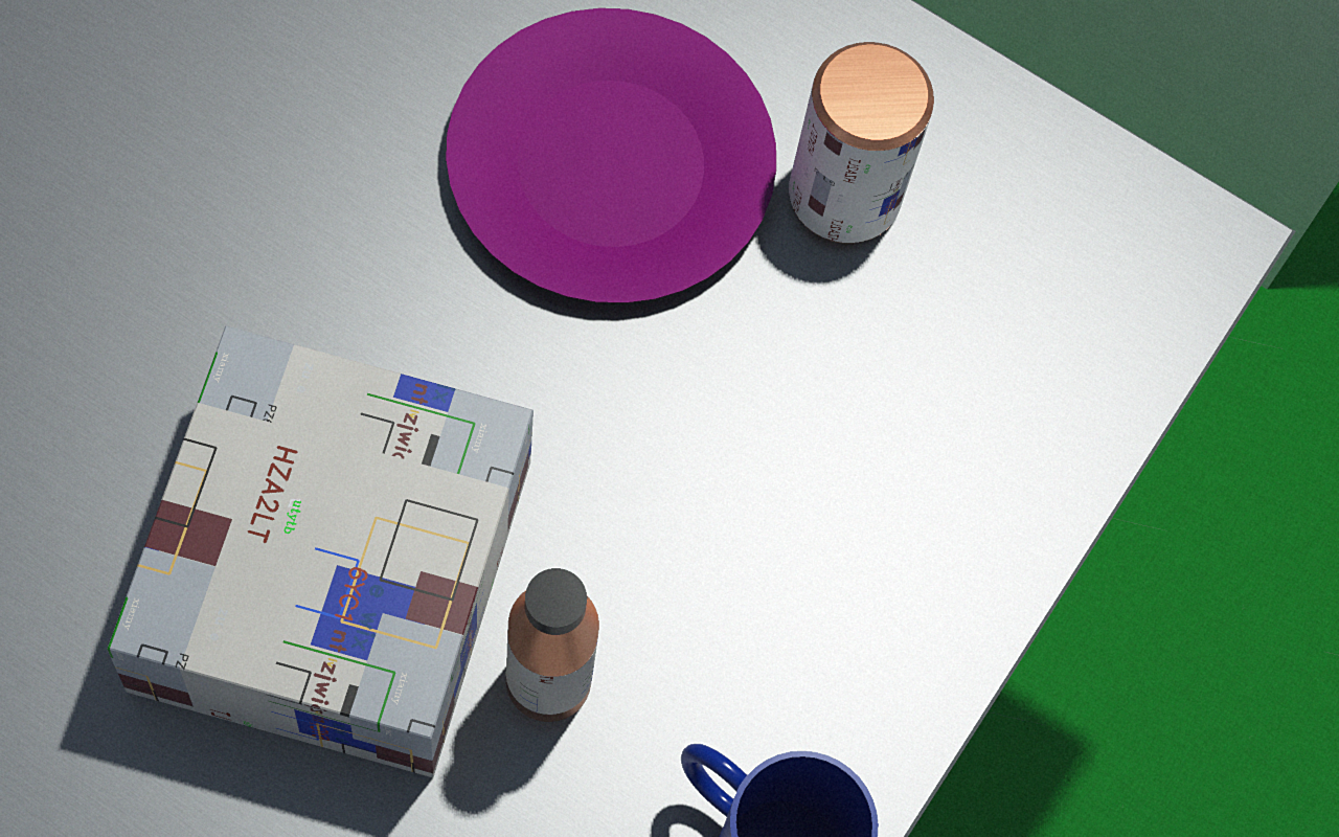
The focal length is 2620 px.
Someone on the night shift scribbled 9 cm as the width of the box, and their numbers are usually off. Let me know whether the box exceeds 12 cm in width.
yes
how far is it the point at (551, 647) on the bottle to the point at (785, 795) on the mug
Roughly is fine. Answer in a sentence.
The vector from the point at (551, 647) on the bottle to the point at (785, 795) on the mug has a length of 17 cm.
